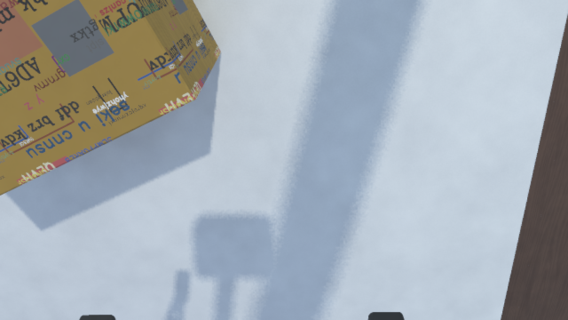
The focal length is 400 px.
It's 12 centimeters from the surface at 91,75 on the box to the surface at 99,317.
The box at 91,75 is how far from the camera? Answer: 20.1 centimeters.
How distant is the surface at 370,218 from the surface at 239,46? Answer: 20.4 centimeters.
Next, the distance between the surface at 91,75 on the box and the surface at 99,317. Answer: 12 centimeters.
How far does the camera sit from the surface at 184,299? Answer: 43.3 centimeters.
